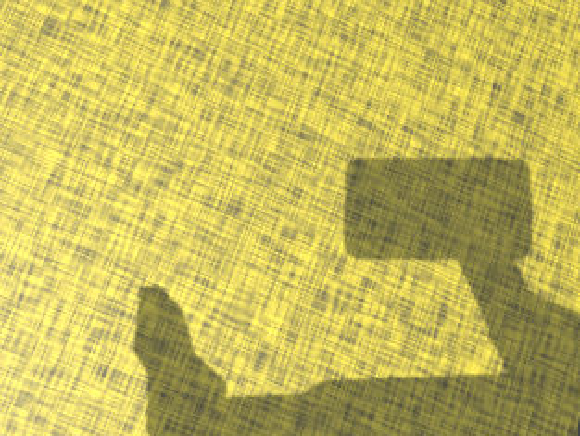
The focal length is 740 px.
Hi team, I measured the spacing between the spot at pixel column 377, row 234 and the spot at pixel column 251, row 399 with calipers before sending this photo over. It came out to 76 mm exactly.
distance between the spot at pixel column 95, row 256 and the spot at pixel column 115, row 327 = 25 mm
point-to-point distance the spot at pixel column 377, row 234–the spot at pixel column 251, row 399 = 76 mm
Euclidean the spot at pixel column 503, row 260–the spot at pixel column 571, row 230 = 31 mm
